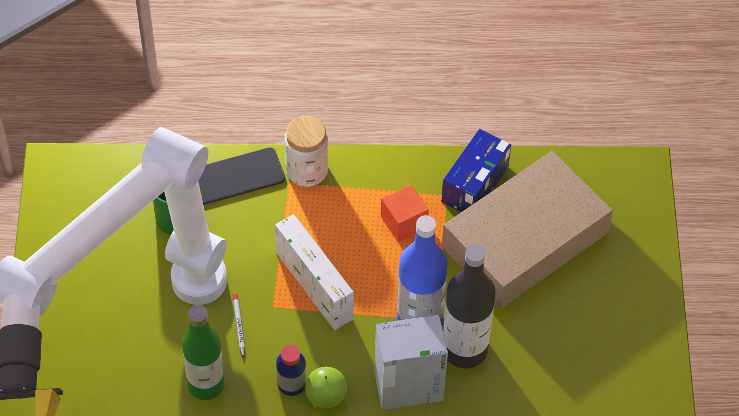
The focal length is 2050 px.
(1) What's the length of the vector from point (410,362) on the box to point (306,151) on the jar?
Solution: about 0.46 m
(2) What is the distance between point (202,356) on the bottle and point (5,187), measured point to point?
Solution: about 1.37 m
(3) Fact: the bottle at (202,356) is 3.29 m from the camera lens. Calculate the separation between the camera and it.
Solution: 3.29 m
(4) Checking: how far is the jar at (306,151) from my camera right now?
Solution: about 3.55 m
